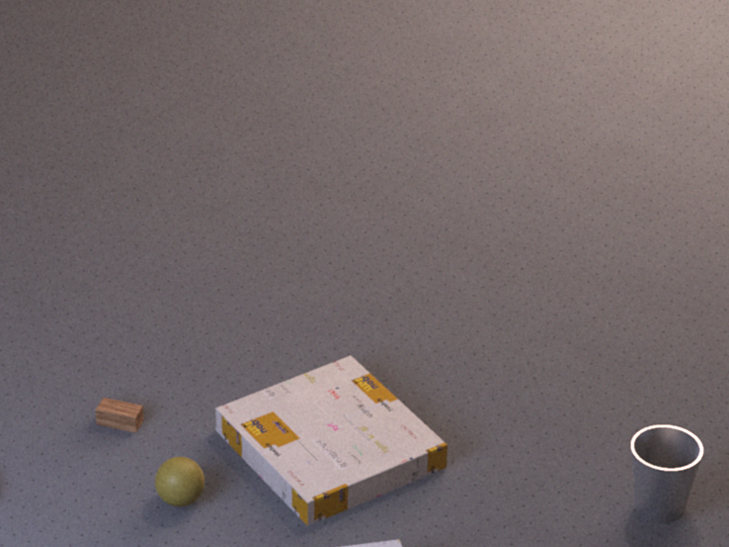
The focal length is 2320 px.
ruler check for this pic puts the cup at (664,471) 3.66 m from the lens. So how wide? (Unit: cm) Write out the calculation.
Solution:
Distance = 366.0 cm (your figure)
Opposite edges: (633, 474), (695, 474)
Span in pixels = 695 - 633 = 62 px
Physical span = distance * span in pixels / focal length = 366.0 * 62 / 2320 = 9.8 cm
